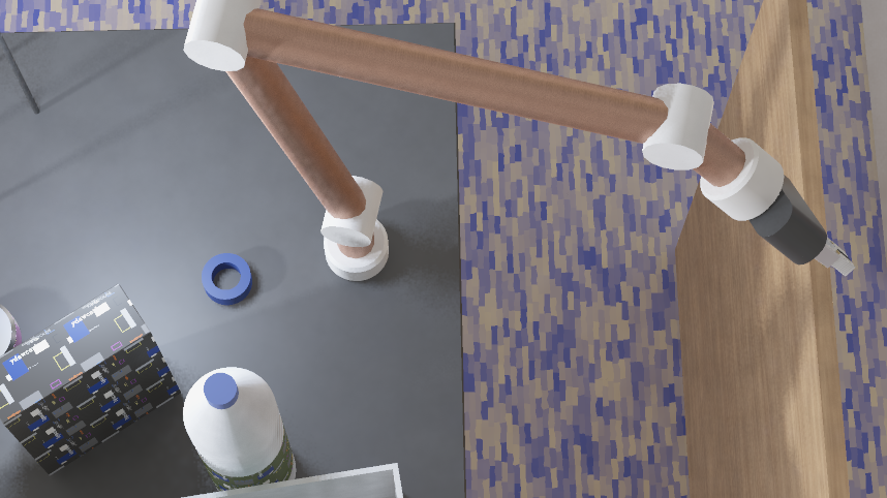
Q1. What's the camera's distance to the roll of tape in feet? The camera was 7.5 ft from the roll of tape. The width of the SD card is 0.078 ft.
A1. 7.5 ft

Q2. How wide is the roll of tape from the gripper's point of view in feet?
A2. 0.2 ft

